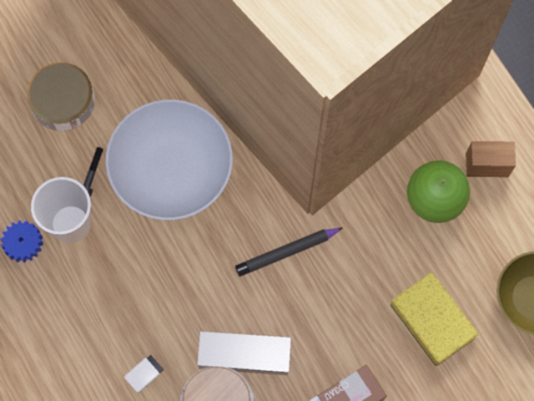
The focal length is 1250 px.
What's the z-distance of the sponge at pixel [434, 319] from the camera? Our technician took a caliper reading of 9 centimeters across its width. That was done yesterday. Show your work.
Real span = 9.0 cm (as stated)
Opposite edges: (412, 335), (454, 303)
Apparent span = √((454 − 412)² + (335 − 303)²) = 53 px
Distance from the camera = focal length × real span ÷ apparent span = 1250 × 9.0 ÷ 53 = 212.3 cm
